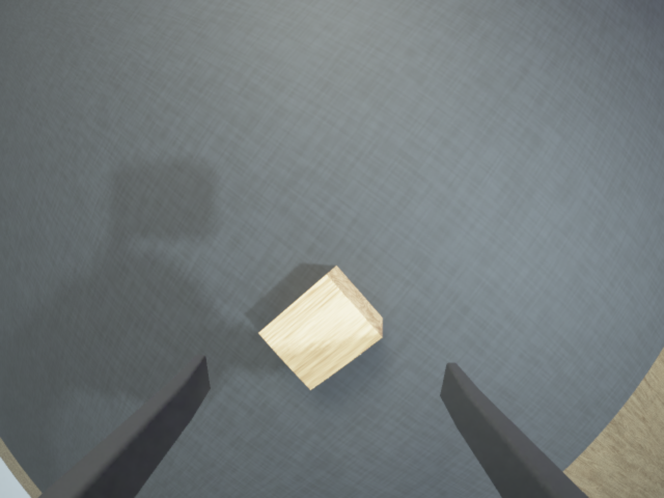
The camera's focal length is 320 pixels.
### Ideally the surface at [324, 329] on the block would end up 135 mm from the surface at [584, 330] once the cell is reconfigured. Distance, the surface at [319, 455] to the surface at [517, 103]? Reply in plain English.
My estimate is 262 mm.

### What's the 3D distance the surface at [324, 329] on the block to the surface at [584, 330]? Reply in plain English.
~168 mm

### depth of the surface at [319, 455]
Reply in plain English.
Around 191 mm.

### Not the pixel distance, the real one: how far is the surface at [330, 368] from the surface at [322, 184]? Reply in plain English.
Straight line: 99 mm.

